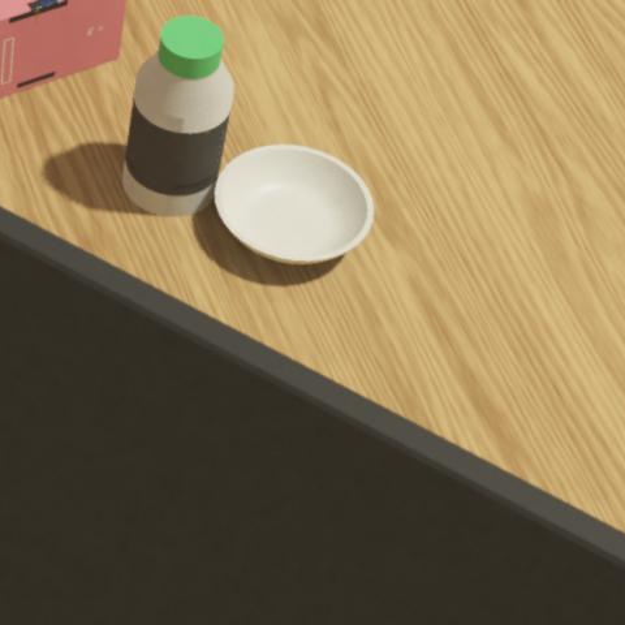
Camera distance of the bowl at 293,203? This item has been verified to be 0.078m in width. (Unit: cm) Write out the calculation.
True size: about 7.8 cm (from the question)
Opposite edges: (215, 191), (372, 217)
Size in the image = sqrt((372 - 215)^2 + (217 - 191)^2) = 159 px
Focal length: about 2150 px
Depth = focal length * true size / size in the image = 2150 * 7.8 / 159 = 105.5 cm
